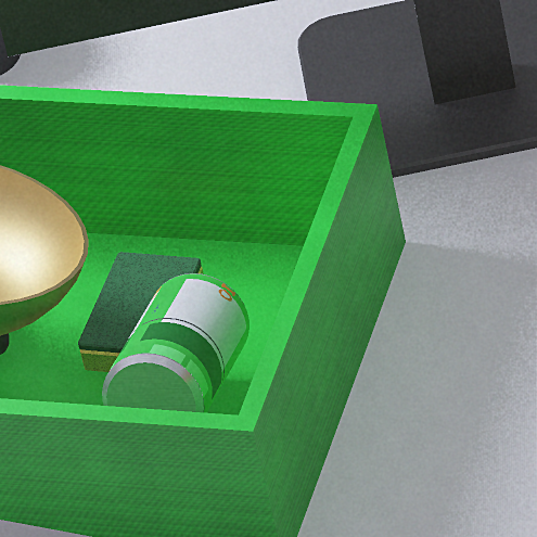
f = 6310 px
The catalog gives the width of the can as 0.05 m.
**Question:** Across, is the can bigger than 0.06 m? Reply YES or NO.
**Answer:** NO.

